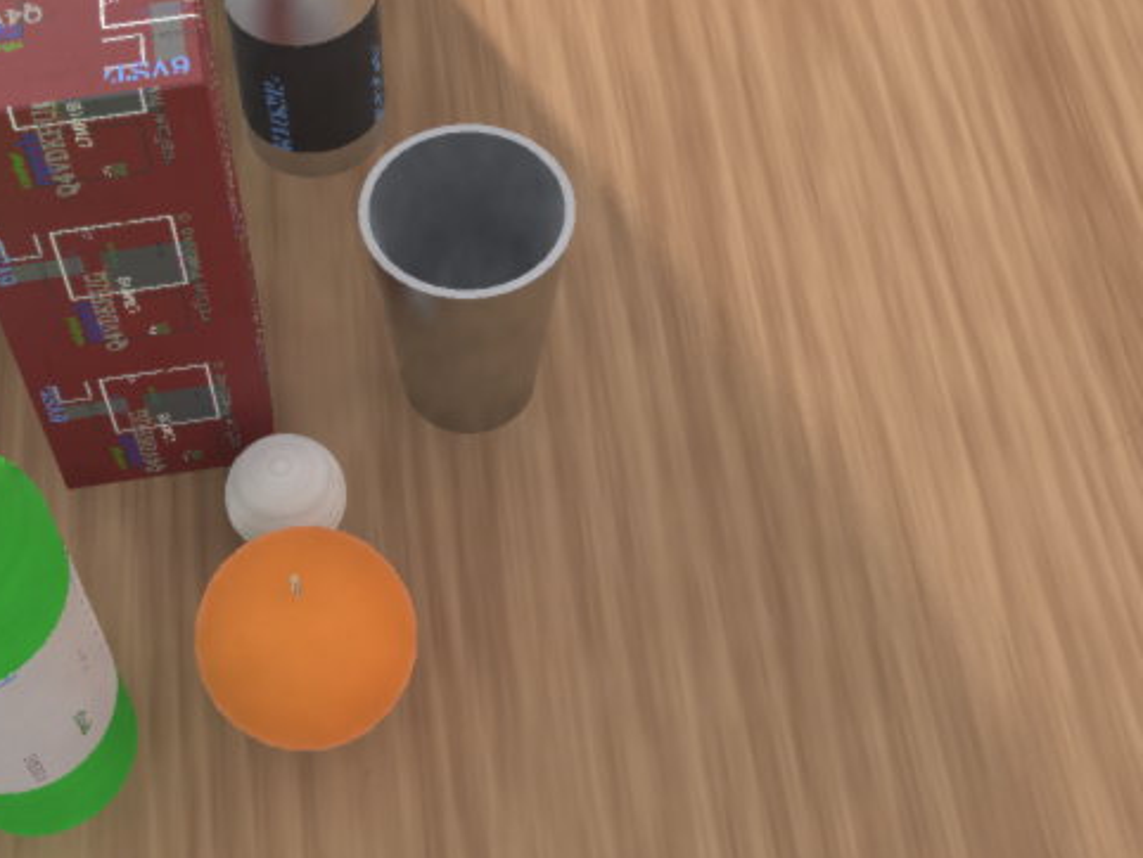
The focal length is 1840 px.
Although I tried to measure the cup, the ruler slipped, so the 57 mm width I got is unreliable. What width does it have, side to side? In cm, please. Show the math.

Distance from the camera ~ 56.3 cm
Opposite edges: (368, 254), (553, 298)
Apparent span = sqrt((553 - 368)**2 + (298 - 254)**2) = 190 px
Actual span = distance from the camera * apparent span / focal length = 56.3 * 190 / 1840 = 5.8 cm
